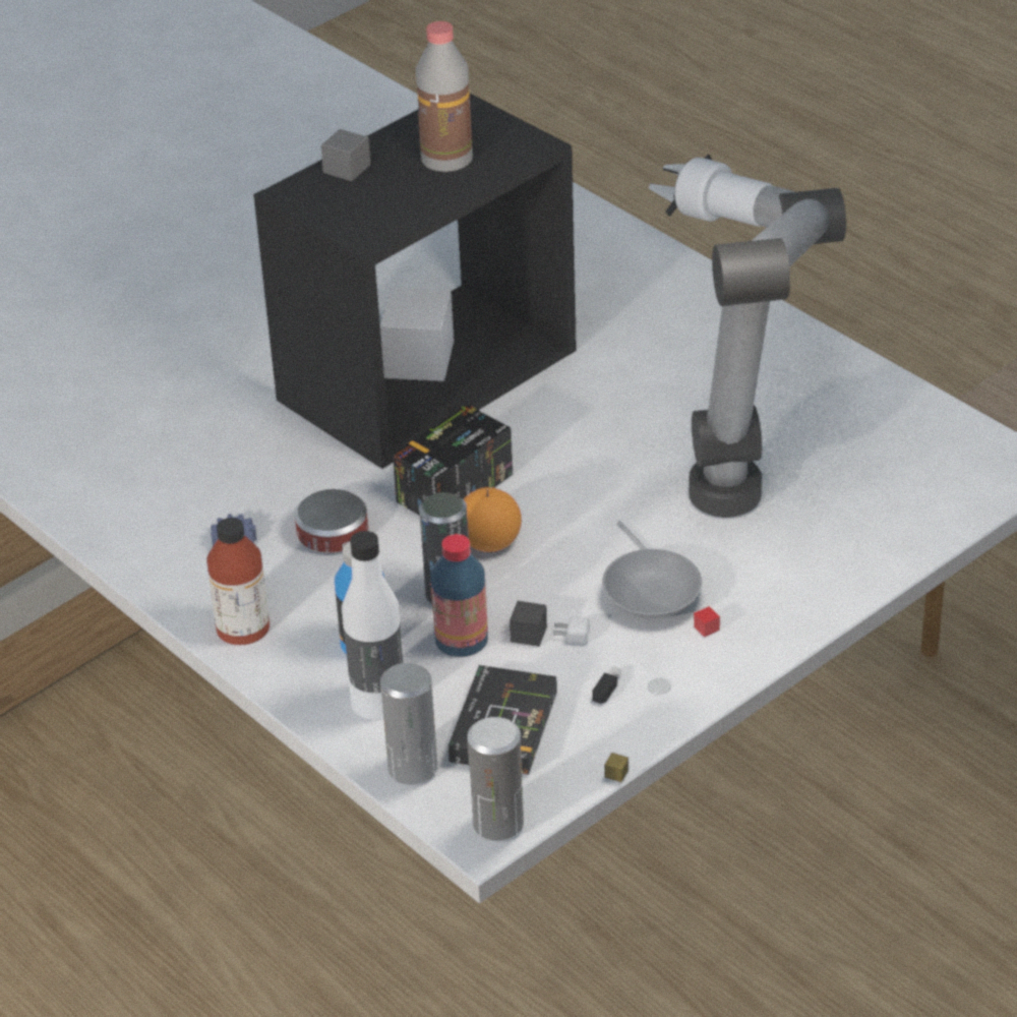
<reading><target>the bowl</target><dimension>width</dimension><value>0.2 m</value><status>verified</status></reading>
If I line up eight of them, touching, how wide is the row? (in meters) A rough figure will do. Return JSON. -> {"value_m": 1.6}
